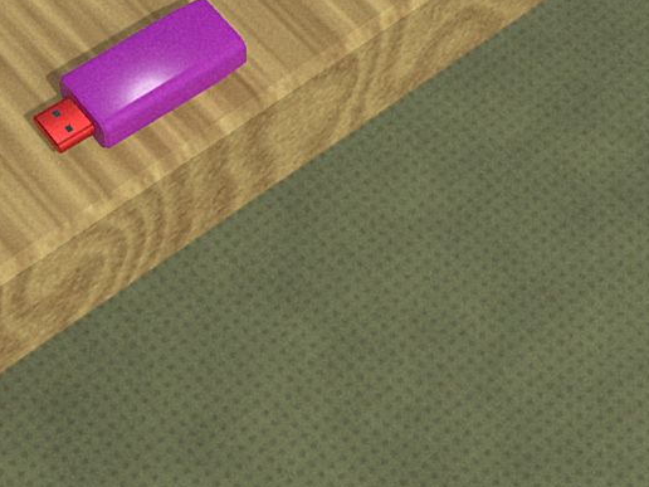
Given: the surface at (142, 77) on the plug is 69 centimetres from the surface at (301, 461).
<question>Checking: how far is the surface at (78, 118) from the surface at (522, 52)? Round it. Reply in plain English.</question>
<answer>Going straight from the surface at (78, 118) to the surface at (522, 52) covers 83 centimetres.</answer>
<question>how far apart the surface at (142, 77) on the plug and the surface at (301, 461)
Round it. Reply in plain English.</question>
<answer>Taking depth into account, the surface at (142, 77) on the plug and the surface at (301, 461) are 69 centimetres apart.</answer>
